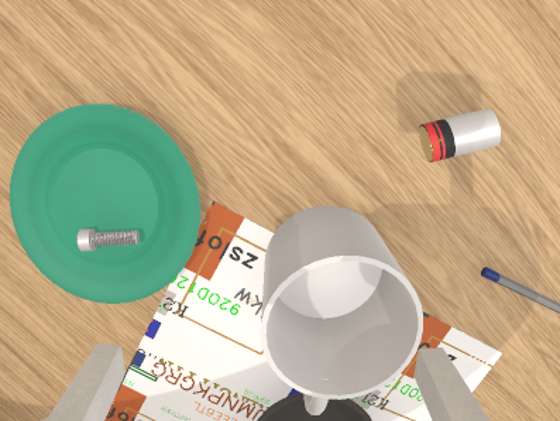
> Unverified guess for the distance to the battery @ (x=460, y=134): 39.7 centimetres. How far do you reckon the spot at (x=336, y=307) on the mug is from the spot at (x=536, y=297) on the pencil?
roughly 16.2 centimetres
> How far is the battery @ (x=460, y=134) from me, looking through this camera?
roughly 29.7 centimetres
